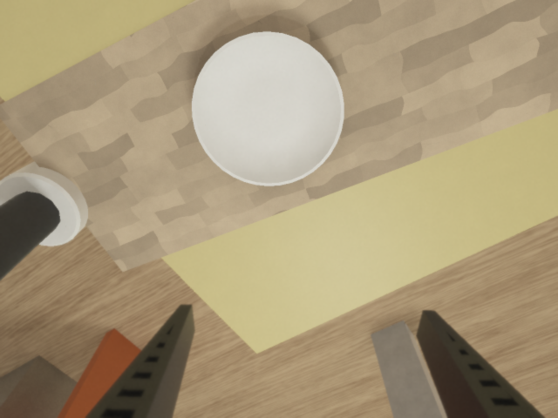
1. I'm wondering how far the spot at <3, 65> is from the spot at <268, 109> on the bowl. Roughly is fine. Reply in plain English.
Straight-line distance, the spot at <268, 109> on the bowl to the spot at <3, 65>: 0.25m.
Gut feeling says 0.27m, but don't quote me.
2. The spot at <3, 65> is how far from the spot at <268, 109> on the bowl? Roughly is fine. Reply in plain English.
A string stretched from the spot at <268, 109> on the bowl to the spot at <3, 65> would measure 0.25m.
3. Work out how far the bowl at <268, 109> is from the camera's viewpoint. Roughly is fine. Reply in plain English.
The bowl at <268, 109> has a depth from the camera of 0.34m.
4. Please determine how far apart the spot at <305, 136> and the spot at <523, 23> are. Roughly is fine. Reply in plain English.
Measured in 3D, the distance from the spot at <305, 136> to the spot at <523, 23> is 0.21m.
